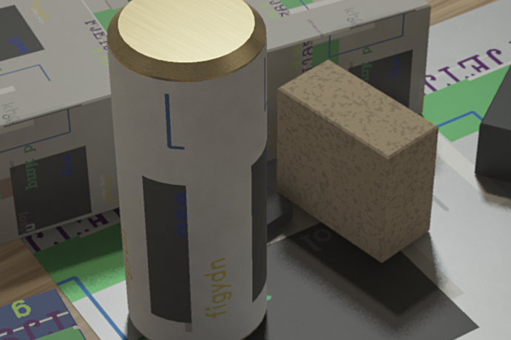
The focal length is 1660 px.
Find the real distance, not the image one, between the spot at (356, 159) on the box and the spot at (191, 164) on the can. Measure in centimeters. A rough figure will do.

10 cm.

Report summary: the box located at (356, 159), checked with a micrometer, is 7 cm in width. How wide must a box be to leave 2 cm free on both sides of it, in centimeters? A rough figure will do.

11 cm.

